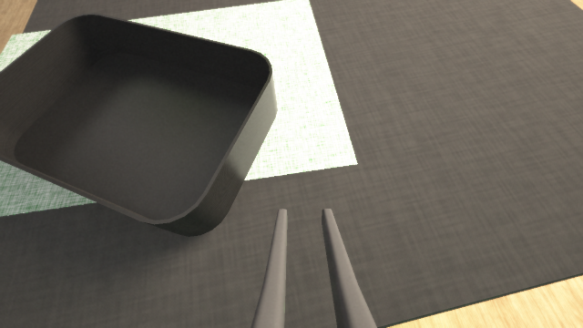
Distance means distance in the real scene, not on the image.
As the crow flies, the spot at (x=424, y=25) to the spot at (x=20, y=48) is 55.2cm.
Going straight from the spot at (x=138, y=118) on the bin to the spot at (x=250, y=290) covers 21.4cm.
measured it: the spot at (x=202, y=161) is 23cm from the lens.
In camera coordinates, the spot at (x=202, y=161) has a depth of 23cm.
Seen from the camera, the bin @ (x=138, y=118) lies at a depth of 25.7cm.
